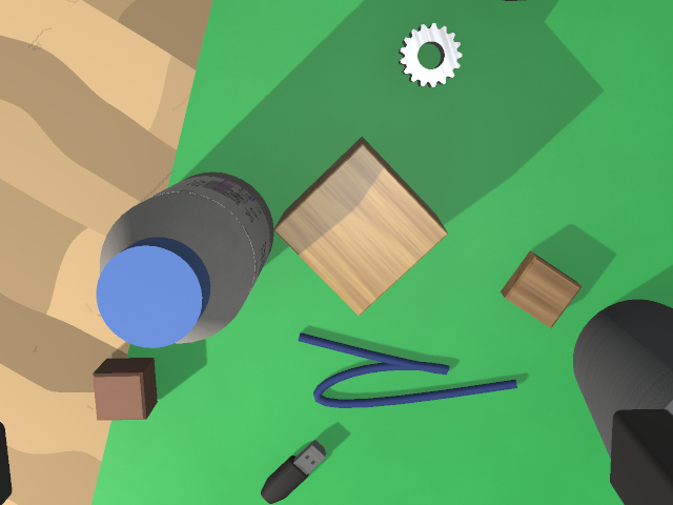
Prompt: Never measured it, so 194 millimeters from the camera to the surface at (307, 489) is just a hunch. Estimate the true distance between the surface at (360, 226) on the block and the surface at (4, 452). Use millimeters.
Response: 164

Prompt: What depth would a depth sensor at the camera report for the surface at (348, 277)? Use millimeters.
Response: 282

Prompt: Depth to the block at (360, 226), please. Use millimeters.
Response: 278

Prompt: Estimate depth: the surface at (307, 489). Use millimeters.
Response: 349

